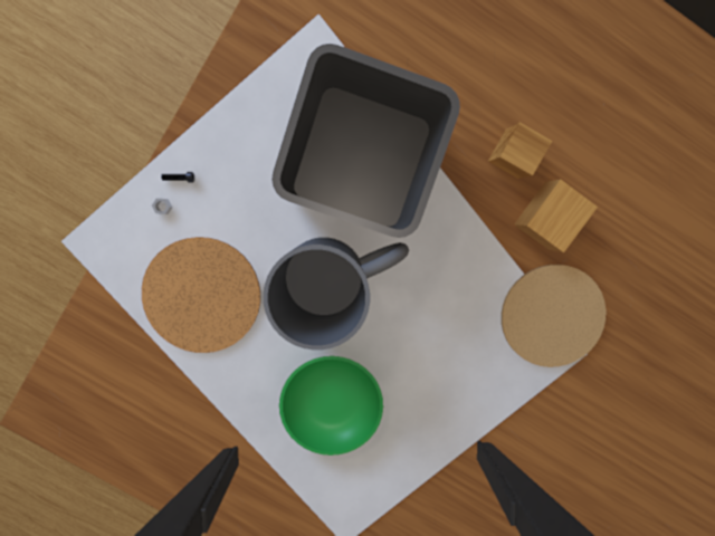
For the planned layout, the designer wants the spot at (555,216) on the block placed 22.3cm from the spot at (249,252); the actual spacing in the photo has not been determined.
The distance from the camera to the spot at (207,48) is 119.3cm.
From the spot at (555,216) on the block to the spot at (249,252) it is 25.2cm.
